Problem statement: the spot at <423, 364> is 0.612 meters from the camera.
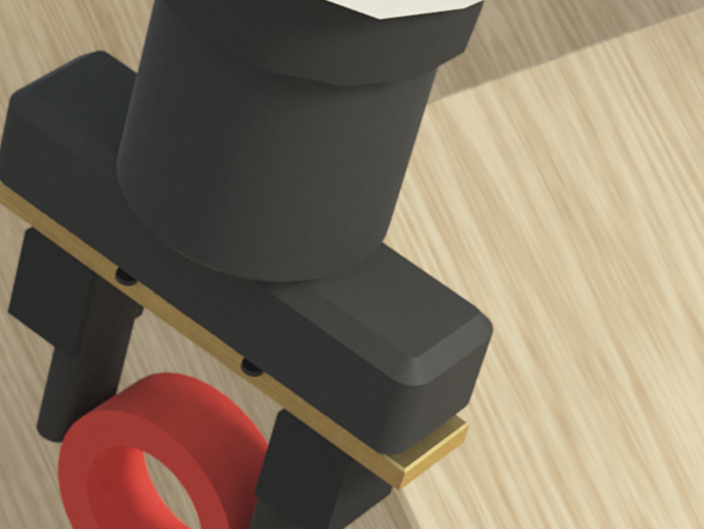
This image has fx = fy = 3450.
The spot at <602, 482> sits 0.967 meters from the camera.
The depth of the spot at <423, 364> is 0.612 meters.
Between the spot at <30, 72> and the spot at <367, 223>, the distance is 1.302 meters.
